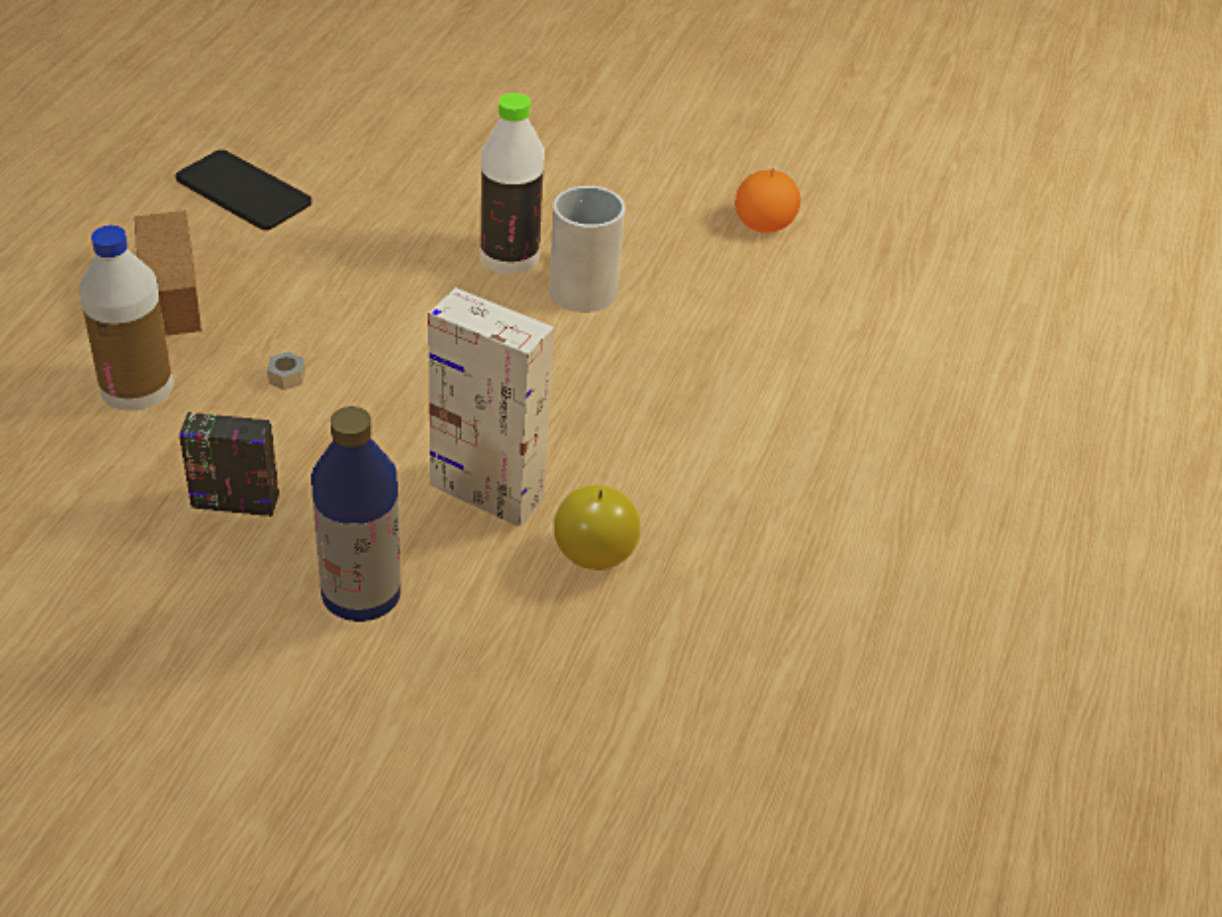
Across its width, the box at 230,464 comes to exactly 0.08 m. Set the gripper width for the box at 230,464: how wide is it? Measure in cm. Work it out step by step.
Real span = 8.0 cm, as given
Answer: 8.0 cm
